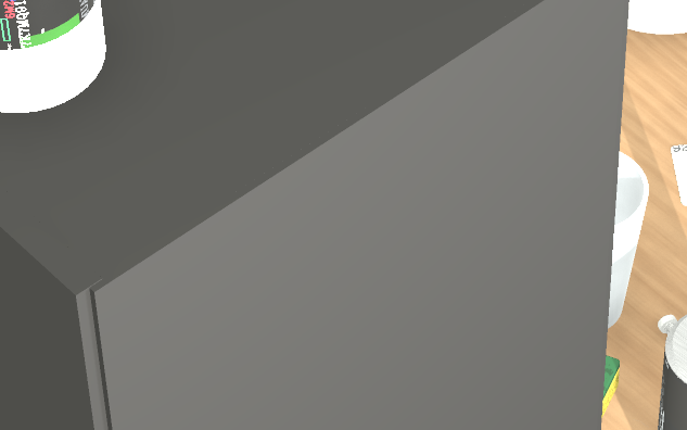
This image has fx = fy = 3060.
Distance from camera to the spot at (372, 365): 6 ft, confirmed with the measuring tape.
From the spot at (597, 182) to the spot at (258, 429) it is 1 ft.
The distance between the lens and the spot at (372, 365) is 6 ft.
